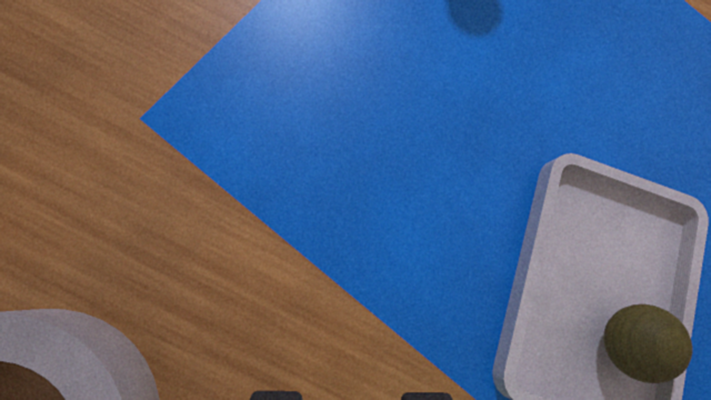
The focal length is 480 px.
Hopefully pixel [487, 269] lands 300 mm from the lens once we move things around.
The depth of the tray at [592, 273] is 277 mm.
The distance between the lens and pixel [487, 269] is 272 mm.
